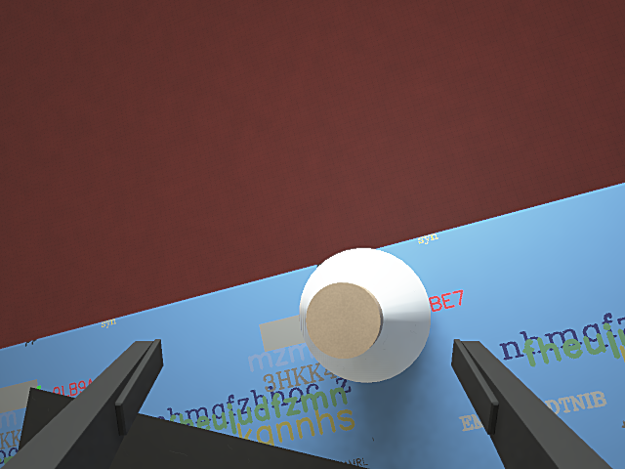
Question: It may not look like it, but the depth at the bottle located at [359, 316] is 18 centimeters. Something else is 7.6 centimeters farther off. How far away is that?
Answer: 25.6 centimeters.

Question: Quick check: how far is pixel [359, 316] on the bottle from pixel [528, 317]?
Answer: 22.9 centimeters.

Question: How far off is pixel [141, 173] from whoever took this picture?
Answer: 154.1 centimeters.

